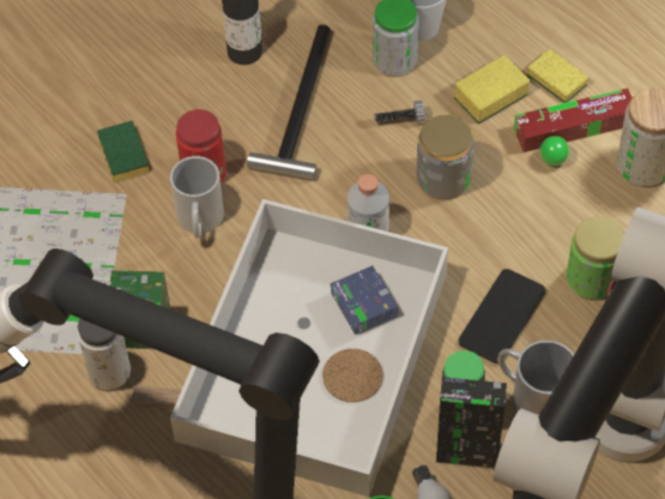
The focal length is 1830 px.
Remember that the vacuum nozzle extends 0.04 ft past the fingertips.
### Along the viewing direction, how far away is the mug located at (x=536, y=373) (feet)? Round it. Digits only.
9

